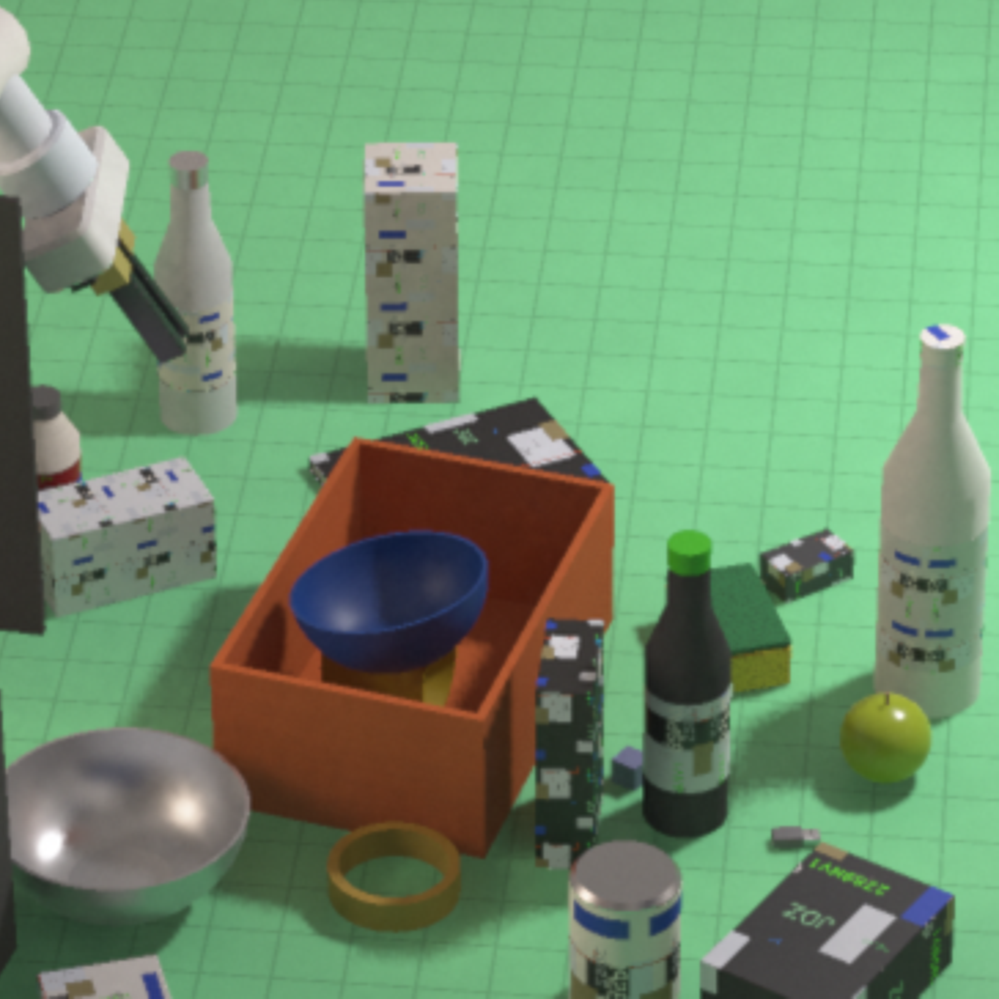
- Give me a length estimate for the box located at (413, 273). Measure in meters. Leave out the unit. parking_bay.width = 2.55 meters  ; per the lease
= 0.21
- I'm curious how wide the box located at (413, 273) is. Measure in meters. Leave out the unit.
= 0.07
